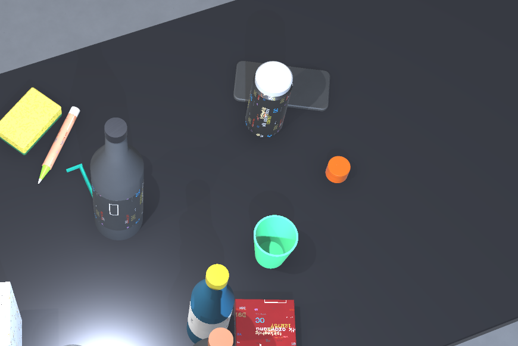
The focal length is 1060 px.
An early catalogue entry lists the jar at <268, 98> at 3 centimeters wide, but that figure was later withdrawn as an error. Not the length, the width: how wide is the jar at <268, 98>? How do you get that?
Distance from the camera ~ 163.2 cm
Opposite edges: (250, 94), (288, 103)
Size in the image = sqrt((288 - 250)**2 + (103 - 94)**2) = 39 px
Real size = distance from the camera * size in the image / focal length = 163.2 * 39 / 1060 = 6.0 cm
